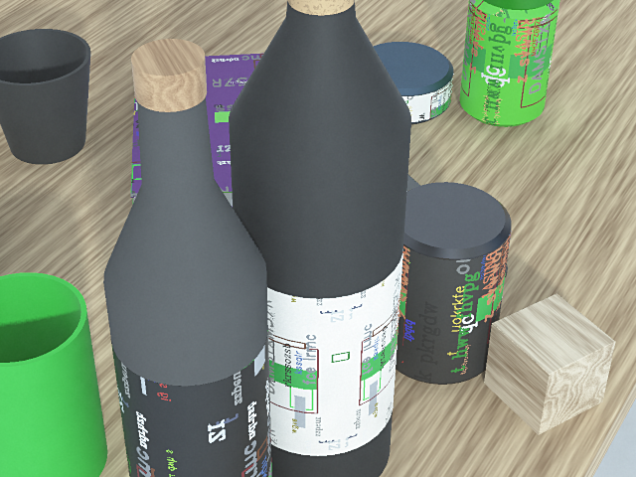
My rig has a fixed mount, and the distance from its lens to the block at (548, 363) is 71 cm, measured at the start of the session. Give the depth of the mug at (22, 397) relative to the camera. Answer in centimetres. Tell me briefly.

It's 63.3 cm away.

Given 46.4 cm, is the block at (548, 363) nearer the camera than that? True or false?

false

